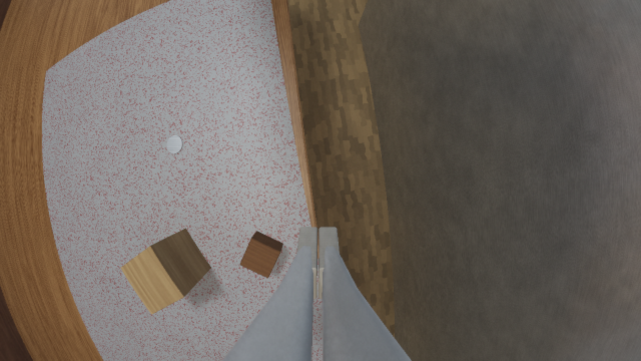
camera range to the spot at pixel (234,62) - 10 inches
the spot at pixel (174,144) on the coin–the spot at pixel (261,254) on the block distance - 6 inches
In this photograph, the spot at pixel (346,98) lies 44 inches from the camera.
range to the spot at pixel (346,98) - 44 inches
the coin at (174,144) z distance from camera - 10 inches
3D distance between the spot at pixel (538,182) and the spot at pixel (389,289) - 40 inches
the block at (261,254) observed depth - 9 inches
